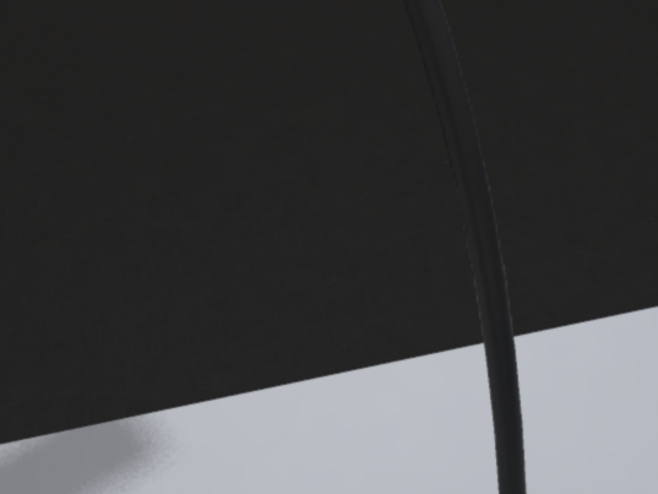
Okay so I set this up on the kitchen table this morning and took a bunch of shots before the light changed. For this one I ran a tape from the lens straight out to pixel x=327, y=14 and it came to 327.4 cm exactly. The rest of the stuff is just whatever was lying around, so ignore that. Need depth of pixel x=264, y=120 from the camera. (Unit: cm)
approximately 279.5 cm
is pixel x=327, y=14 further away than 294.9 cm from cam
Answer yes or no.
yes
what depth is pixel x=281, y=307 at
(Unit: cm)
approximately 219.6 cm
